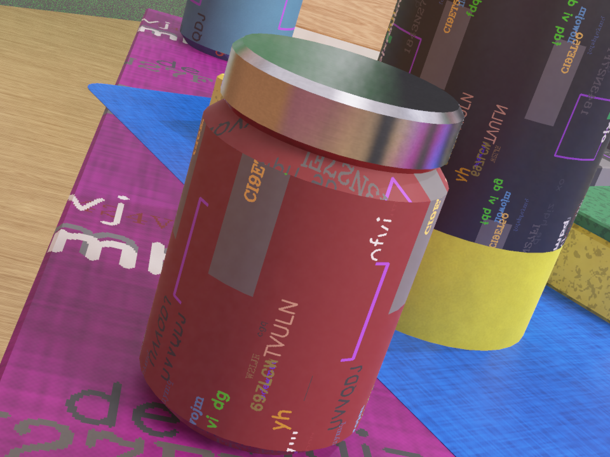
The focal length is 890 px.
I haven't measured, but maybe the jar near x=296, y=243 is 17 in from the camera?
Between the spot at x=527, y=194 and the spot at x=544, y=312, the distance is 3.7 in.
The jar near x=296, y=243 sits 7.7 in from the camera.
